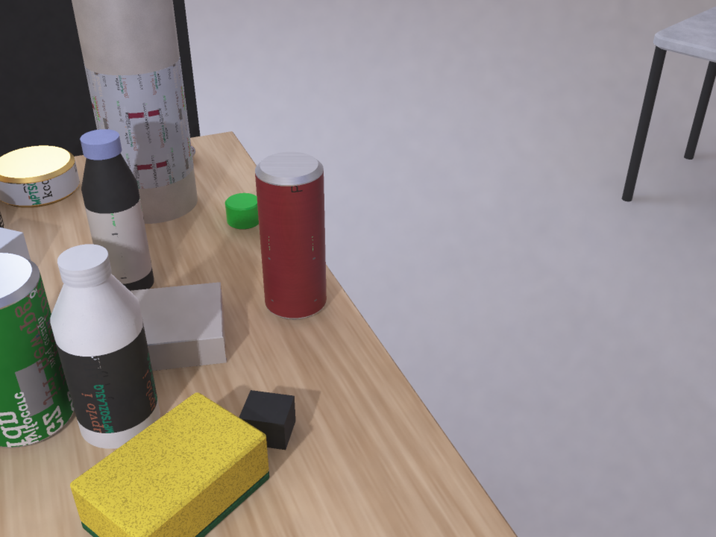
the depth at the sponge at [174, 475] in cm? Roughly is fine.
46 cm

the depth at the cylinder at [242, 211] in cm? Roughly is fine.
76 cm

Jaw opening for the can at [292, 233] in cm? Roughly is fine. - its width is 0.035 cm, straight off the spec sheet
It looks closer to 5 cm, so I'd double-check that 0.035 cm.

